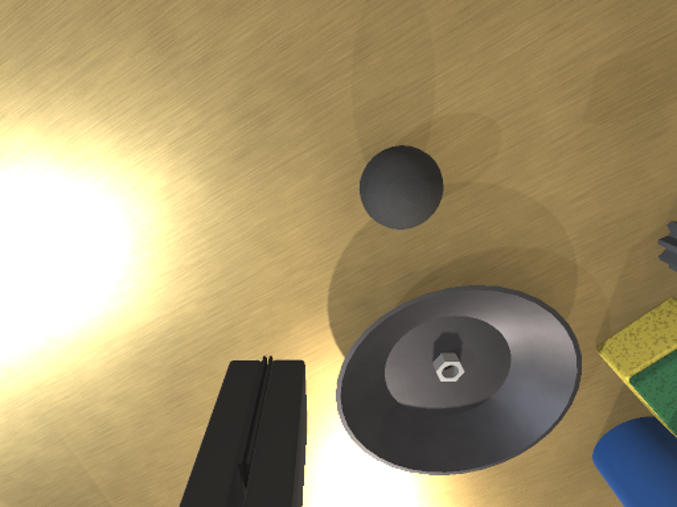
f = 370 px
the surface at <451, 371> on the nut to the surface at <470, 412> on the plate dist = 4.3cm.
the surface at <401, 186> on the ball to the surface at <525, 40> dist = 9.4cm.
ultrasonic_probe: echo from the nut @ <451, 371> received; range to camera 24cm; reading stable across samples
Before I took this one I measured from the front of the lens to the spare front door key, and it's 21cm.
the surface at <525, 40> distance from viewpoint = 17.2cm.
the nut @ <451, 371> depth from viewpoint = 24cm.
